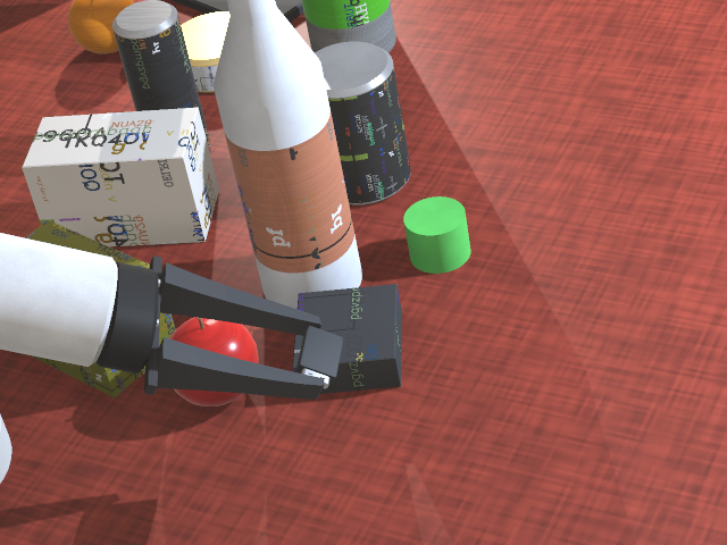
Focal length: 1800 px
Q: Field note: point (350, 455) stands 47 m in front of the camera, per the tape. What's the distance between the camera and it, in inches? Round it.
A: It looks closer to 47 inches, so I'd double-check that 47 m.
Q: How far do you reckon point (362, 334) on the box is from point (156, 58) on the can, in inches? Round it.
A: Somewhere around 12 inches.
